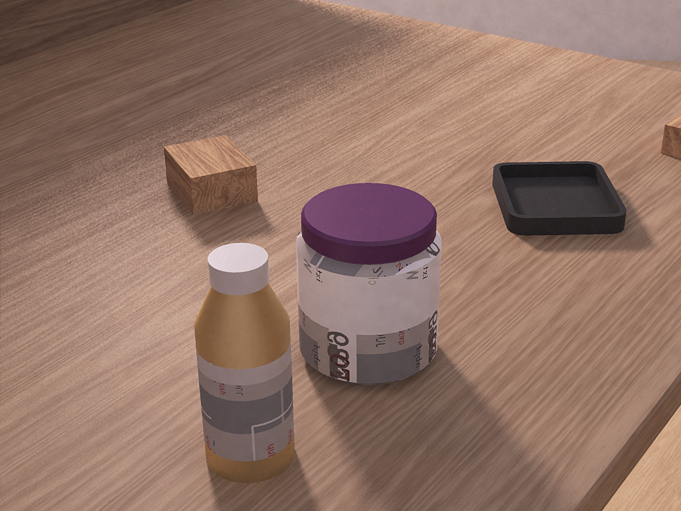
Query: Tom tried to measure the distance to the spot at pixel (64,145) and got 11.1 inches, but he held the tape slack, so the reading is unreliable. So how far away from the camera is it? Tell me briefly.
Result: Seen from the camera, the spot at pixel (64,145) lies at a depth of 38.2 inches.
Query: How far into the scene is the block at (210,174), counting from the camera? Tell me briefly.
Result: The block at (210,174) has a depth from the camera of 33 inches.
